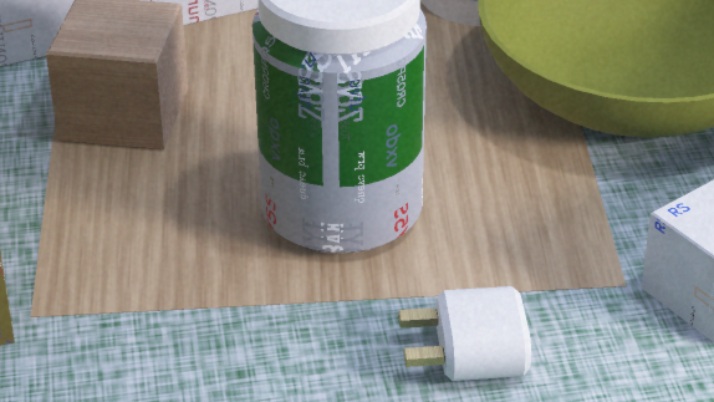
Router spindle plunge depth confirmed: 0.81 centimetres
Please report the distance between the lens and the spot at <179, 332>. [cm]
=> Roughly 69.3 centimeters.
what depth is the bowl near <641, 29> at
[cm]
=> Roughly 85.6 centimeters.
